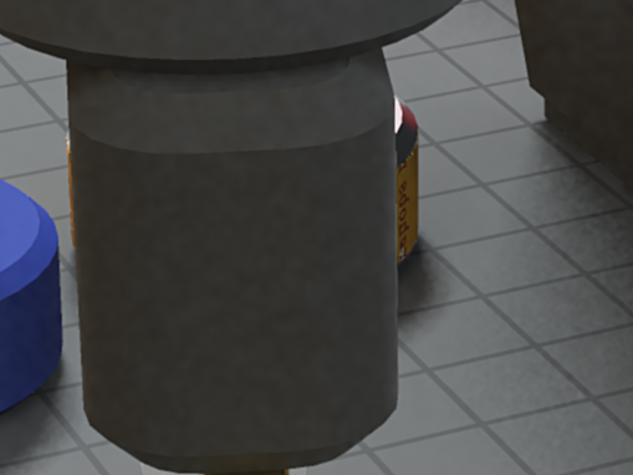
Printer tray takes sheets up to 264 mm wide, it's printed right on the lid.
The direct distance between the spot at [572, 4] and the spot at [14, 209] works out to 162 mm.
